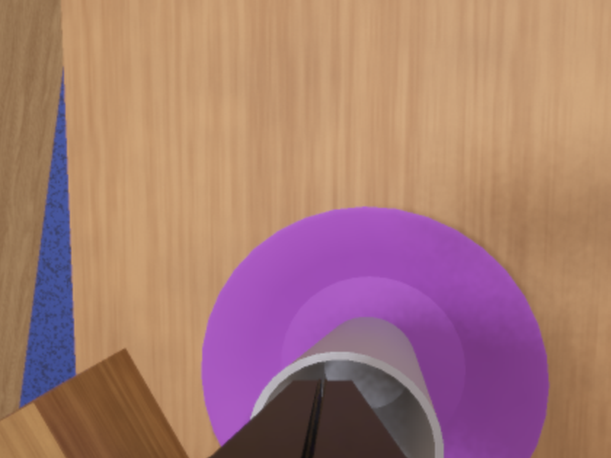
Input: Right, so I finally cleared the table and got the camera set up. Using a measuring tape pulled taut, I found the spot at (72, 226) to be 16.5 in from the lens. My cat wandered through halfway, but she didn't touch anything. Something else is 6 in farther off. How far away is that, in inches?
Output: That would be 22.5 in.
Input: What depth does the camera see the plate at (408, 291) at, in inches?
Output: 14.5 in.
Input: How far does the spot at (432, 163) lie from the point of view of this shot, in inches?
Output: 14.2 in from the camera.
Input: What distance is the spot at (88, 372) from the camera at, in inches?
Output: The camera is 14.7 in from the spot at (88, 372).
